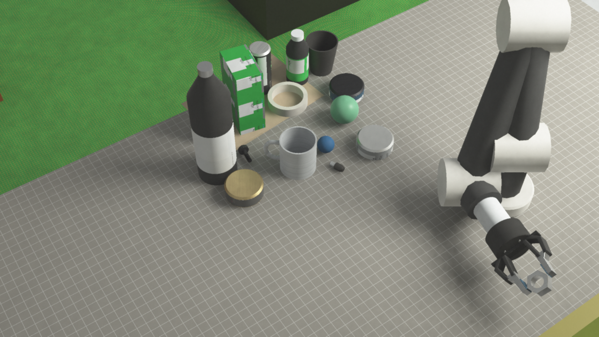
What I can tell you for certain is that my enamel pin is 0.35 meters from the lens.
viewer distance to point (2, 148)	2.69 meters
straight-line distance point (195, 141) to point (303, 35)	0.39 meters
